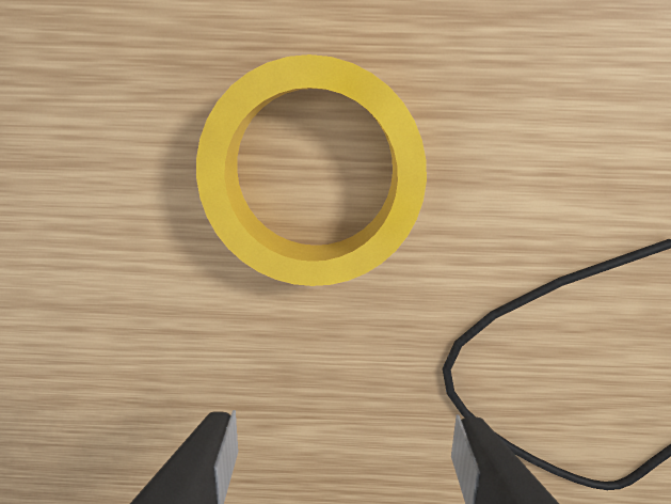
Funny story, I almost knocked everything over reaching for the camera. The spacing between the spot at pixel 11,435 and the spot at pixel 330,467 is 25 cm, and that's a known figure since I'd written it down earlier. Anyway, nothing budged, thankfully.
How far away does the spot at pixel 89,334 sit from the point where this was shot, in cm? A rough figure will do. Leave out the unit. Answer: 32
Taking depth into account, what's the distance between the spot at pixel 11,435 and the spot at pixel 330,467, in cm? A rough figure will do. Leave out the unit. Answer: 25
